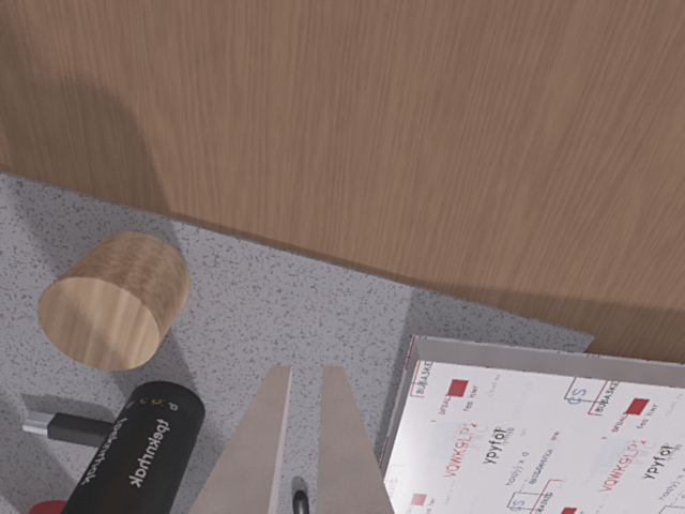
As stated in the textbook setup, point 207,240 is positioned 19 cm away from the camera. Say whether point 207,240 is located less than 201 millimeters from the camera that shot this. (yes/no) yes
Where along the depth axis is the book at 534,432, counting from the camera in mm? 219
